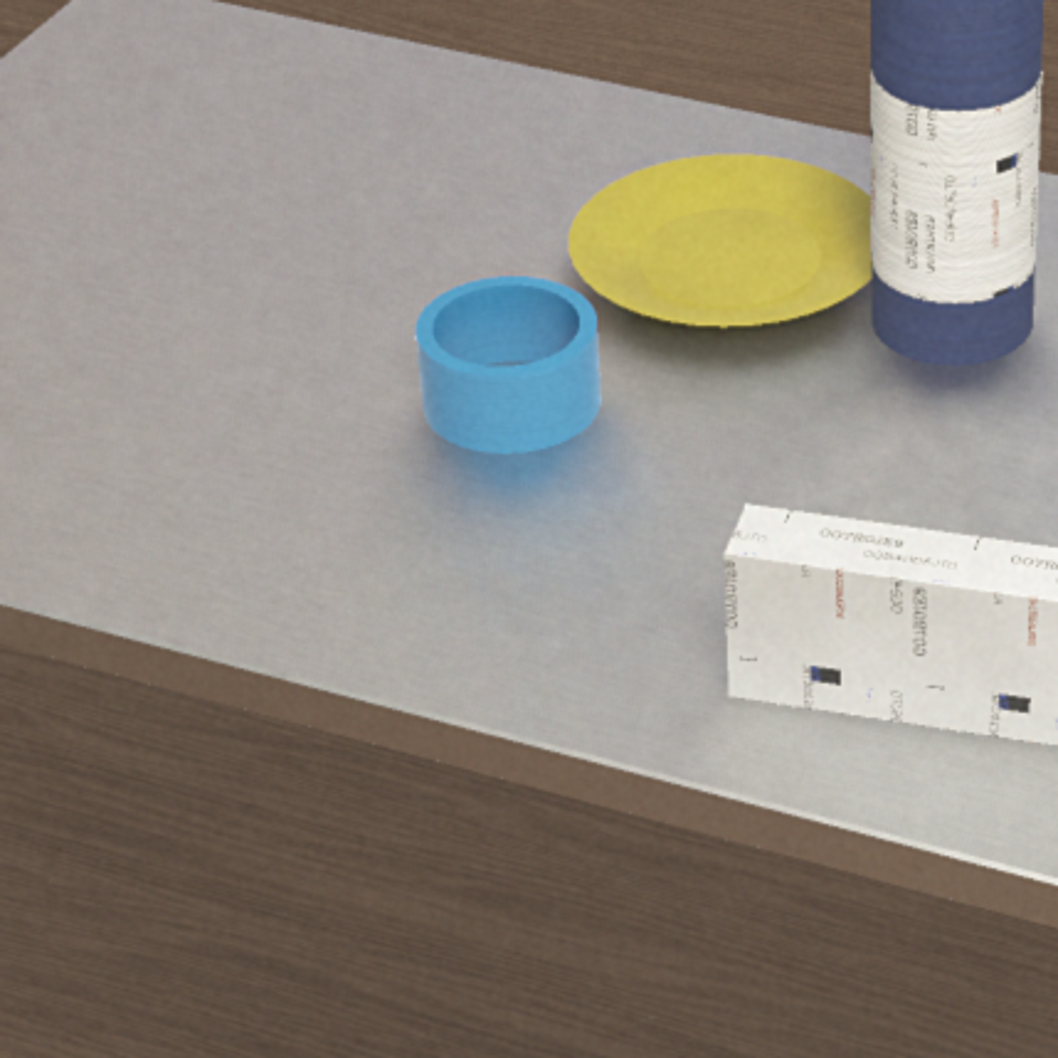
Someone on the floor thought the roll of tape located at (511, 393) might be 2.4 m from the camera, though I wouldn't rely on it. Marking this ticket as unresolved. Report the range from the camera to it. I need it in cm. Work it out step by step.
Physical size ≈ 9.0 cm
Opposite edges: (421, 372), (598, 357)
Apparent size = √((598 − 421)² + (372 − 357)²) = 178 px
Focal length ≈ 3510 px
Distance from the camera = focal length × physical size ÷ apparent size = 3510 × 9.0 ÷ 178 = 177.5 cm
